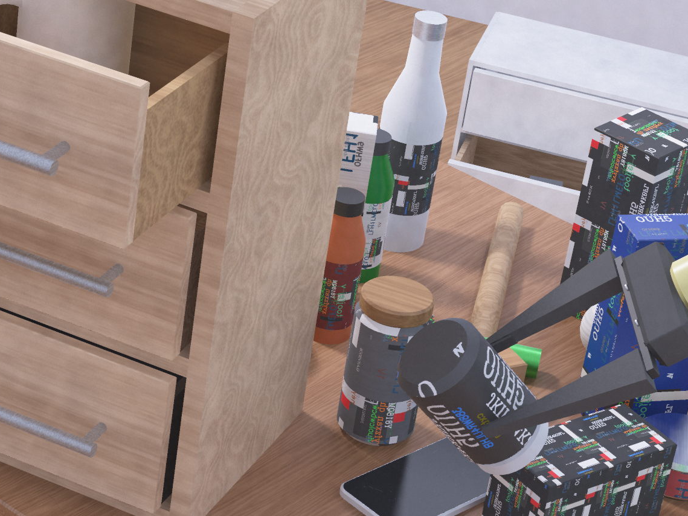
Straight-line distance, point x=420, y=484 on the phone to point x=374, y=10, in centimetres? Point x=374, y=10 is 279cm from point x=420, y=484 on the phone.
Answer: 279
